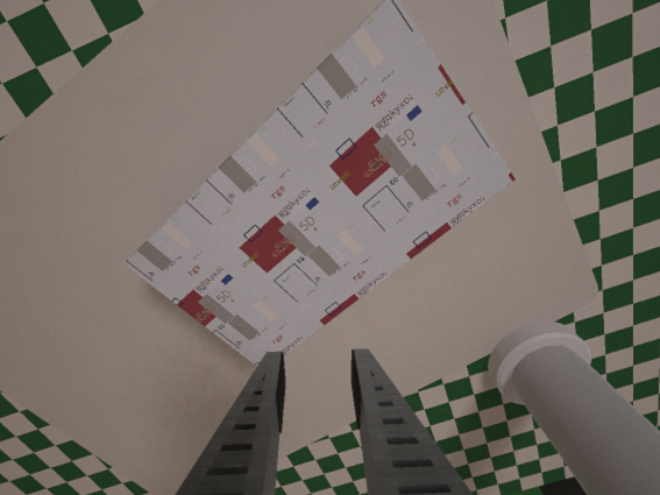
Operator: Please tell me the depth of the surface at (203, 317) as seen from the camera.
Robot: 0.23 m
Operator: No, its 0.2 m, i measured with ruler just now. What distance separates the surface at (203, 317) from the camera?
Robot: 0.2 m
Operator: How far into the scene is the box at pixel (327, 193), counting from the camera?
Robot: 0.18 m
